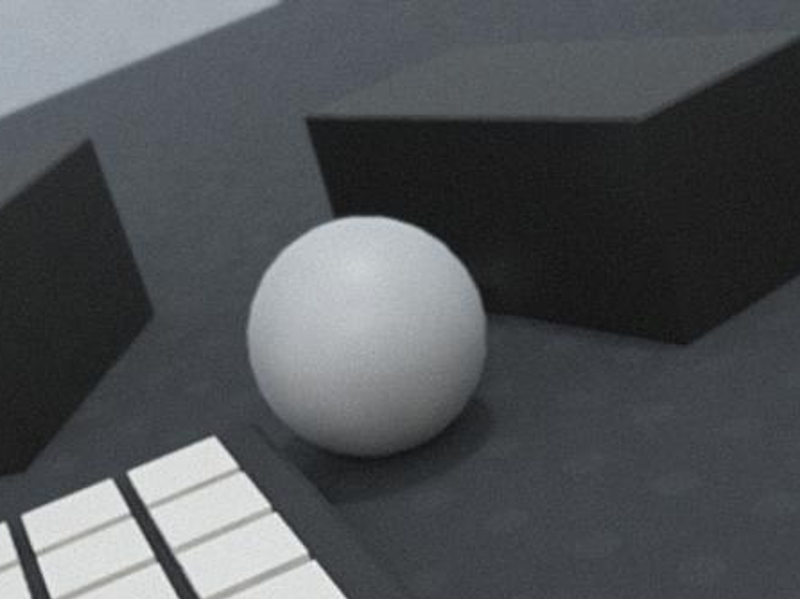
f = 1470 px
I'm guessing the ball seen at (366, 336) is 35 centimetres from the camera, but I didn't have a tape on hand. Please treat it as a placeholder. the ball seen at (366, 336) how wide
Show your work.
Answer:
Depth ≈ 25.5 cm
Endpoints: (282, 253), (450, 420)
Apparent span = √((450 − 282)² + (420 − 253)²) = 237 px
Real span = depth × apparent span ÷ focal length = 25.5 × 237 ÷ 1470 = 4.1 cm
